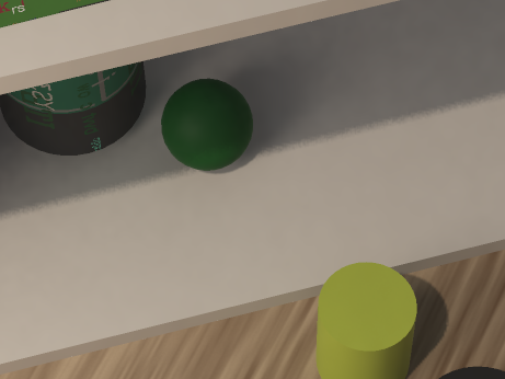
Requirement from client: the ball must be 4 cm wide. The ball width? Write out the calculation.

Depth ≈ 80.9 cm
Edge pixels: (161, 124), (252, 124)
Apparent size = 252 − 161 = 91 px
Focal length ≈ 1890 px
Real size = depth × apparent size / focal length = 80.9 × 91 / 1890 = 3.9 cm
